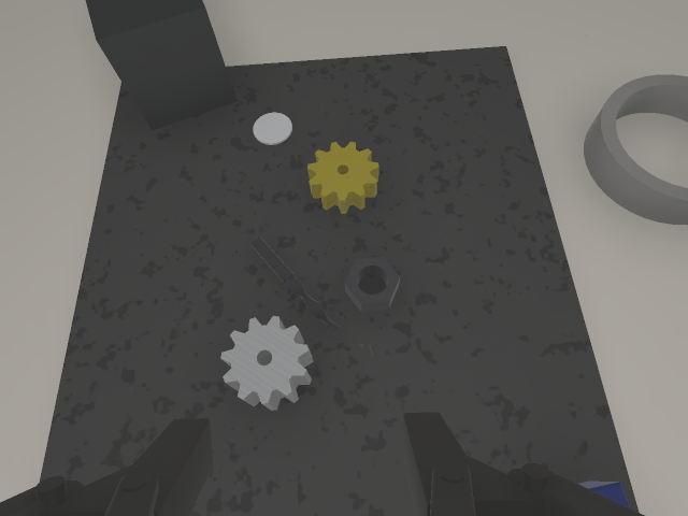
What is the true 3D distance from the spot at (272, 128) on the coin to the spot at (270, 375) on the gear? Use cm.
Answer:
16.7
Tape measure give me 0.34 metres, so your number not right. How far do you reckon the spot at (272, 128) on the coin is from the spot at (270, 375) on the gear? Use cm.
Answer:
34
